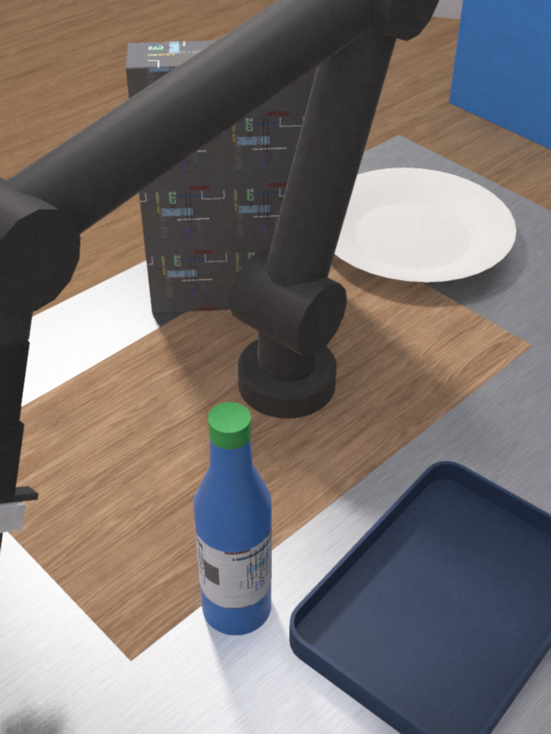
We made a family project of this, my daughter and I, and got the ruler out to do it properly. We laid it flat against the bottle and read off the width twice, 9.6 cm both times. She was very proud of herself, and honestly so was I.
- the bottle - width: 9.6 cm
